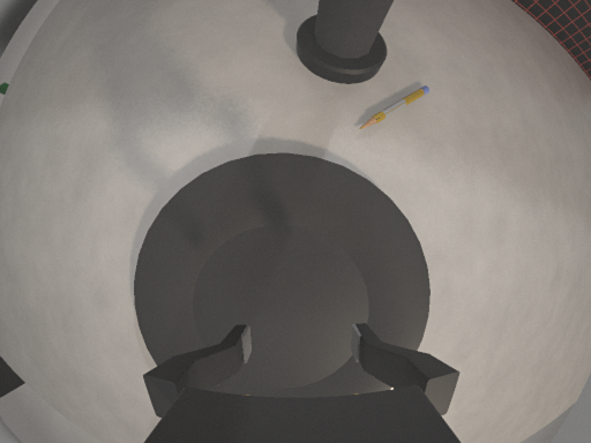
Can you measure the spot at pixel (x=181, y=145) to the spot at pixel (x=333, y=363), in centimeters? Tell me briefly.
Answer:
Around 23.9 centimeters, point to point.
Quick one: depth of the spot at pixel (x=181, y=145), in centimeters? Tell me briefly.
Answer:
Somewhere near 19.5 centimeters.
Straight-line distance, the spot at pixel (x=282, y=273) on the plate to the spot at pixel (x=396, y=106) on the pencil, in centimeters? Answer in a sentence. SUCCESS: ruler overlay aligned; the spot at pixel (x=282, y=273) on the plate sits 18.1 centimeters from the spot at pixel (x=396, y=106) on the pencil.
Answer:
That's given as 18.1 centimeters.
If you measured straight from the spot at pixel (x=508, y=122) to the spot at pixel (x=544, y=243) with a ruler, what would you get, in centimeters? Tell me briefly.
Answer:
Straight line: 17.1 centimeters.
